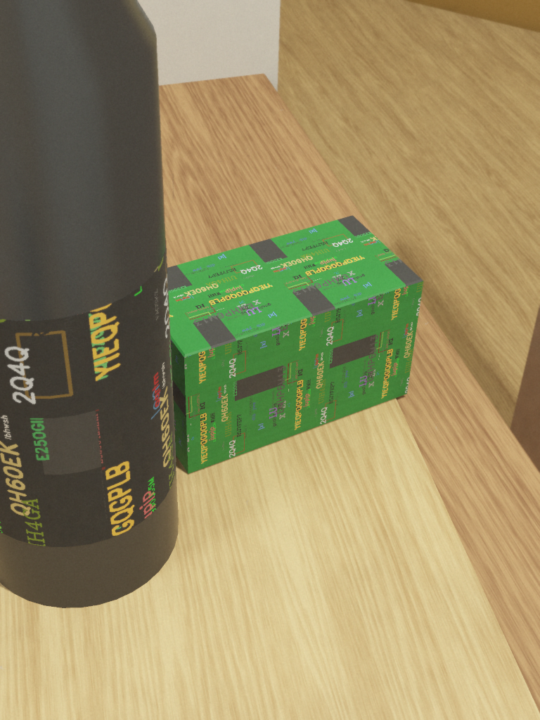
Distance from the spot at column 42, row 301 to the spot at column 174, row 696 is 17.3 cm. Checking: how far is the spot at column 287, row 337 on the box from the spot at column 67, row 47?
I get 21.2 cm.

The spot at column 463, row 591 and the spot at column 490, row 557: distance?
Straight line: 2.6 cm.

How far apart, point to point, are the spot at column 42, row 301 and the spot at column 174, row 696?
You said it's 17.3 cm.

